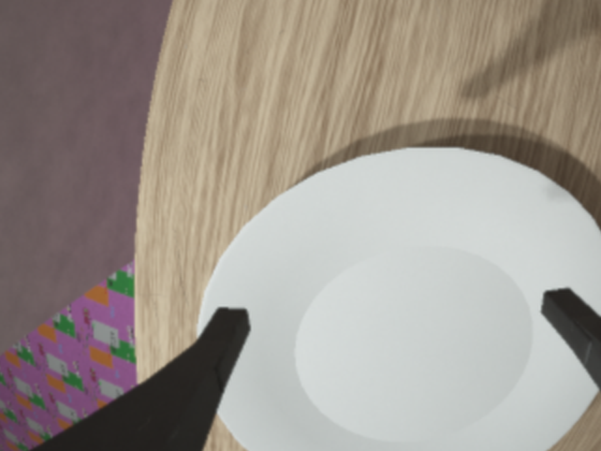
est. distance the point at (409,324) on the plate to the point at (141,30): 72 centimeters
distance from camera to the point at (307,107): 20 centimeters
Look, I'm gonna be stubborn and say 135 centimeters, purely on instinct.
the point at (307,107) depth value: 20 centimeters
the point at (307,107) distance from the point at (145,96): 68 centimeters
